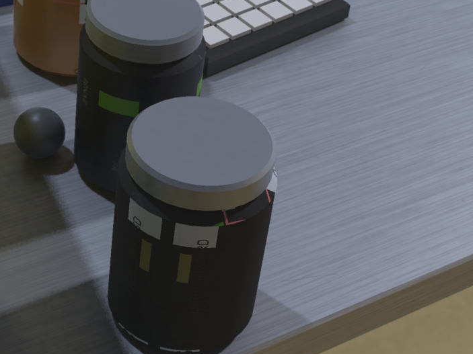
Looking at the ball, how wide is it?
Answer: Roughly 2.8cm
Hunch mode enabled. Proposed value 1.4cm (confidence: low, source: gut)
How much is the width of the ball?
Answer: Roughly 2.8cm
